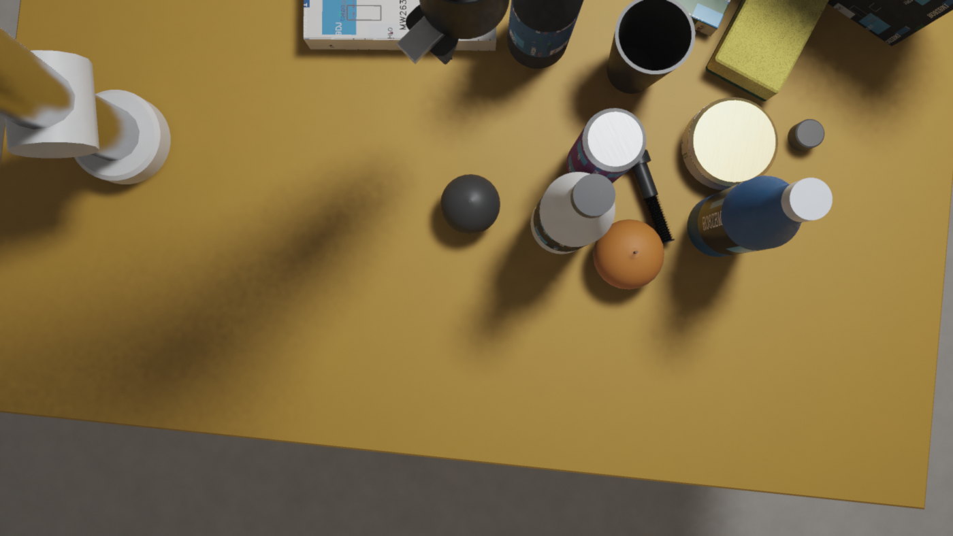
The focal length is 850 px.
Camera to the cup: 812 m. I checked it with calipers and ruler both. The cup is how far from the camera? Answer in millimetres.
Roughly 812 mm. The 812 m figure must have the wrong number or unit.
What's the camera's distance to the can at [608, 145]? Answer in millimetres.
697 mm
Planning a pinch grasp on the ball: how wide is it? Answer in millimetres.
55 mm
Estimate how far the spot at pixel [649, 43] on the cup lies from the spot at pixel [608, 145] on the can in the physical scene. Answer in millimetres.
171 mm
